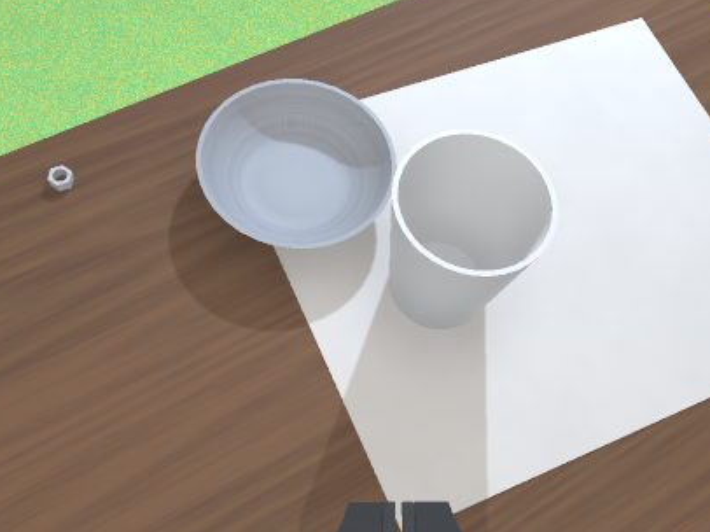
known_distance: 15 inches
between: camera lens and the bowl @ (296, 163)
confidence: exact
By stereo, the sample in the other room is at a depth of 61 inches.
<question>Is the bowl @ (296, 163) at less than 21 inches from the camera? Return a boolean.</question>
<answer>true</answer>
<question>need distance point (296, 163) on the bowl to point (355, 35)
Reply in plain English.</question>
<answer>3.4 inches</answer>
